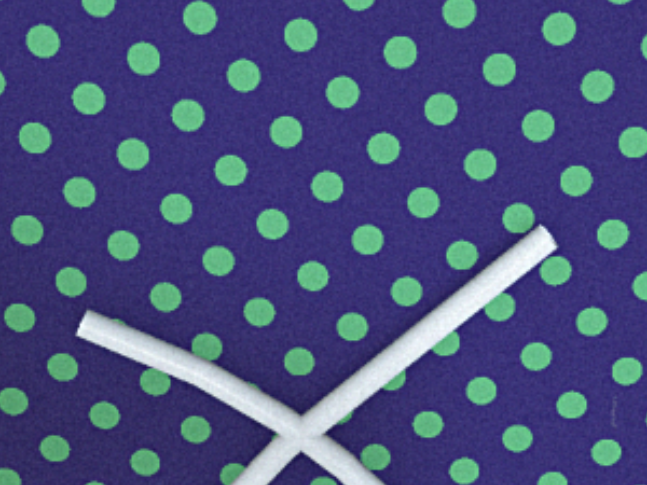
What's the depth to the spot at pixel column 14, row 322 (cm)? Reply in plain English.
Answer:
It's about 23.2 cm away.
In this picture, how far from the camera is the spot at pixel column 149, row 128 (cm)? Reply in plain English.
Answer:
That's 22 cm.
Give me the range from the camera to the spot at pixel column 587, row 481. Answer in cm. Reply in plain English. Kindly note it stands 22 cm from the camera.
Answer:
It's 22 cm away.
